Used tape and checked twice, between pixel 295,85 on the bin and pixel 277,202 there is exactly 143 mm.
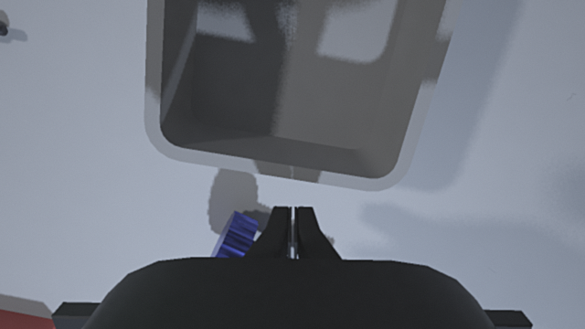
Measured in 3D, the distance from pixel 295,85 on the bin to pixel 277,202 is 143 mm.
